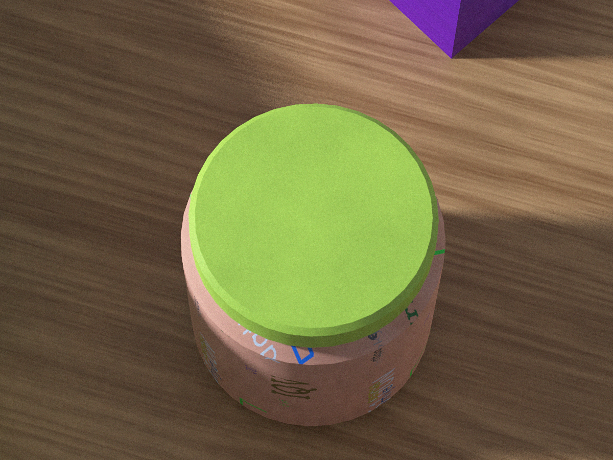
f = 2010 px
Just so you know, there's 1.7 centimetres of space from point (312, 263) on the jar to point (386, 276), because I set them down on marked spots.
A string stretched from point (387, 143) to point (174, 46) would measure 10.8 centimetres.
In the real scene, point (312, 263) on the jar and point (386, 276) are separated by 1.7 centimetres, point to point.
